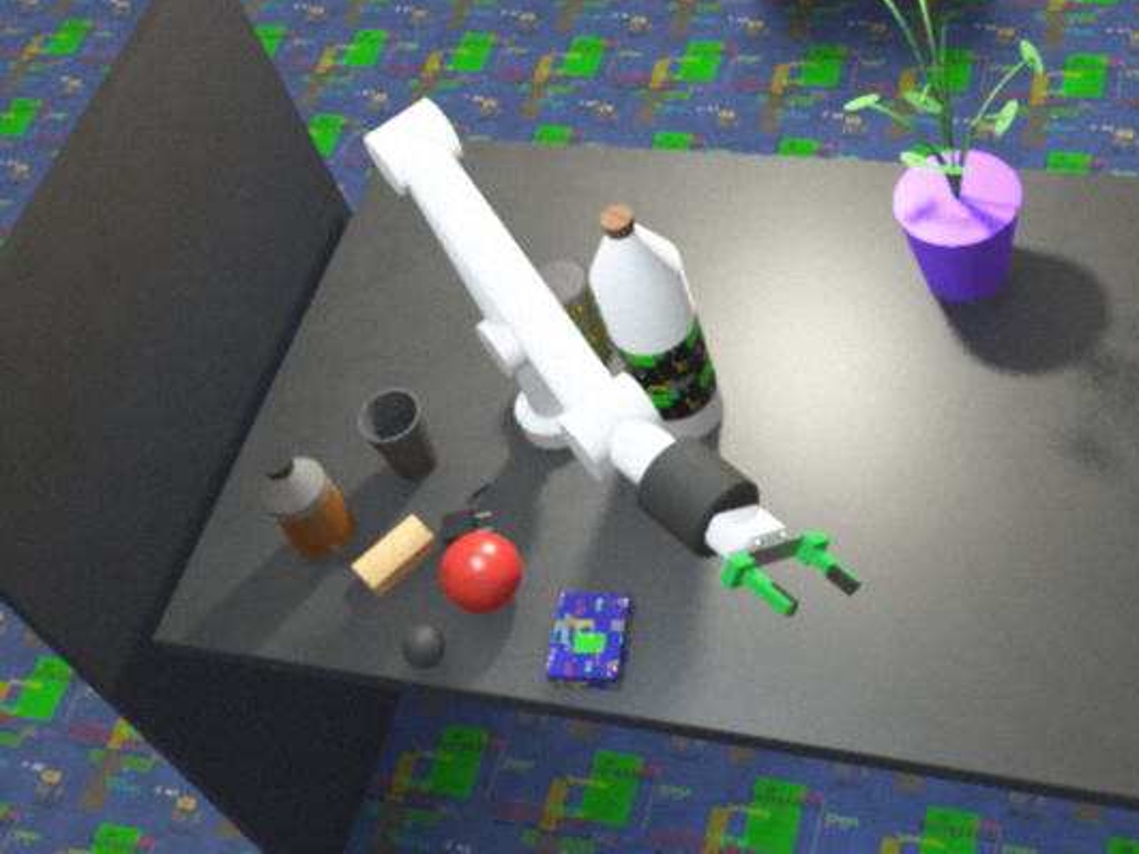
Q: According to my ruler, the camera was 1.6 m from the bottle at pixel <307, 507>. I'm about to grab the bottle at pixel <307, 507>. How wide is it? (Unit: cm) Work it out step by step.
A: Depth = 160.0 cm (as stated)
Edge pixels: (279, 522), (332, 487)
Size in pixels = √((332 − 279)² + (522 − 487)²) = 64 px
Focal length ≈ 1750 px
Real size = depth × size in pixels / focal length = 160.0 × 64 / 1750 = 5.9 cm
